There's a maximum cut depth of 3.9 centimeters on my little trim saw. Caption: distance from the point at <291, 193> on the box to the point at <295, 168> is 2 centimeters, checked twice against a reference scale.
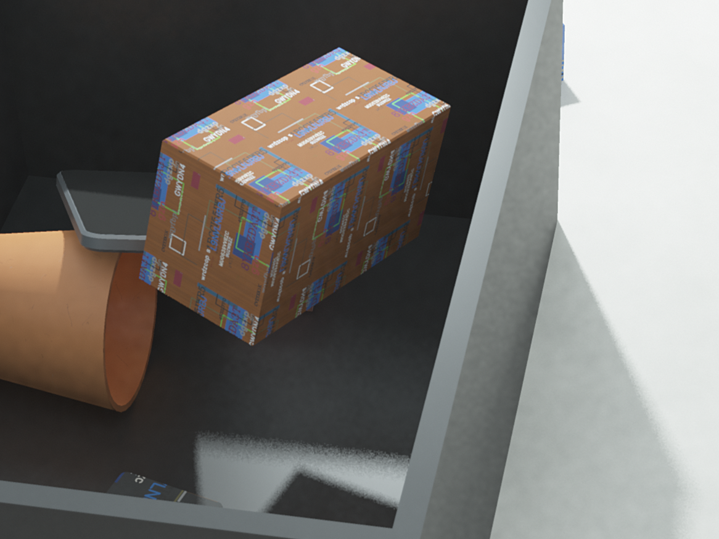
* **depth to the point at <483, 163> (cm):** 119.6
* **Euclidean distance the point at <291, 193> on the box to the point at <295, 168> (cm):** 2
